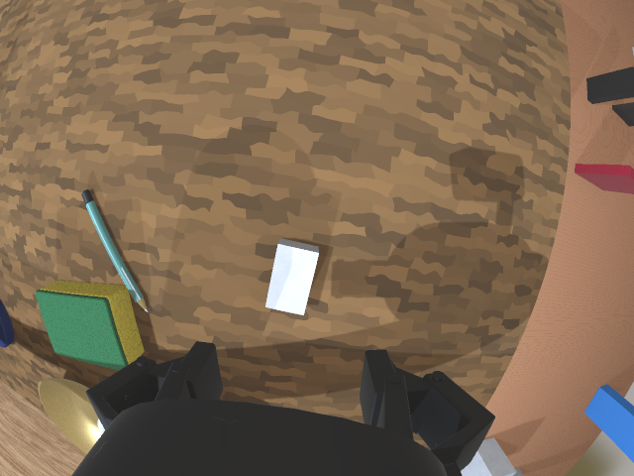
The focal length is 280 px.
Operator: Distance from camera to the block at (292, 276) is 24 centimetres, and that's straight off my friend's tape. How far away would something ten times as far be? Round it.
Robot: 240 centimetres
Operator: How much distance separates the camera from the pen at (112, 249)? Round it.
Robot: Roughly 24 centimetres
